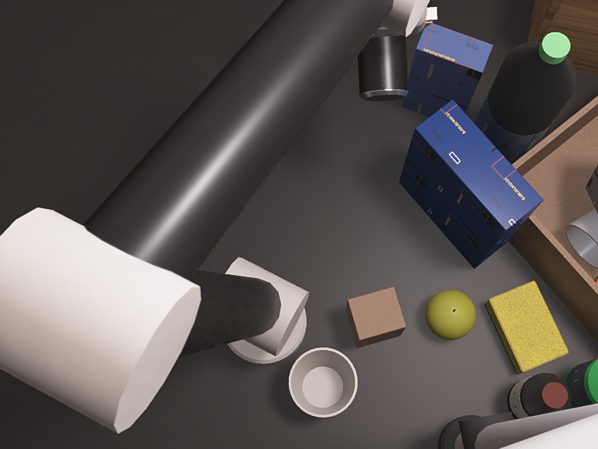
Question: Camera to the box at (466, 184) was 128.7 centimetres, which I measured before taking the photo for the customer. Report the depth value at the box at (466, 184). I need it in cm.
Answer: 128.7 centimetres

